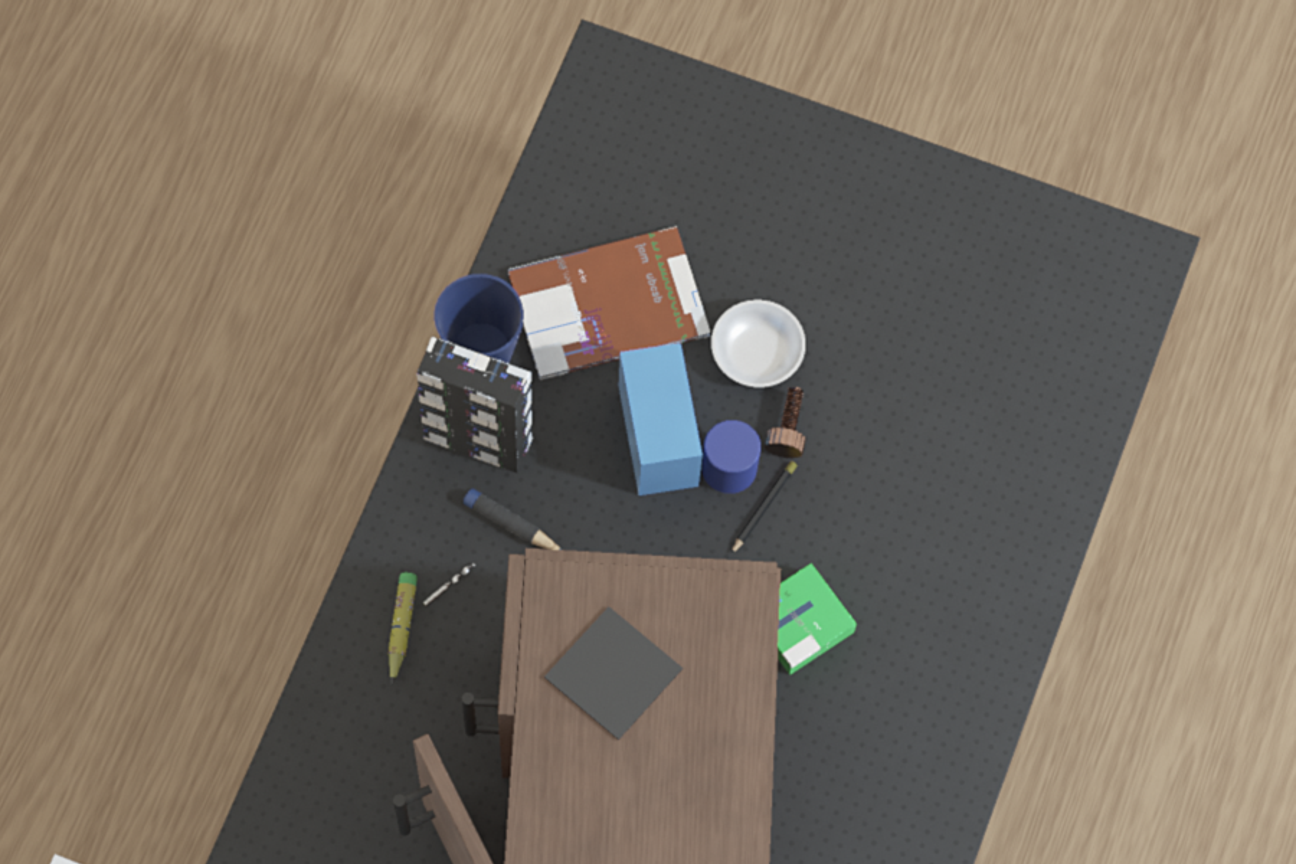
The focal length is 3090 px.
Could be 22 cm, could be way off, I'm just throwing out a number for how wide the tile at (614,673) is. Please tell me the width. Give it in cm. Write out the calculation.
Depth ≈ 271.4 cm
Opposite edges: (578, 641), (650, 705)
Size in pixels = √((650 − 578)² + (705 − 641)²) = 96 px
Physical size = depth × size in pixels ÷ focal length = 271.4 × 96 ÷ 3090 = 8.4 cm
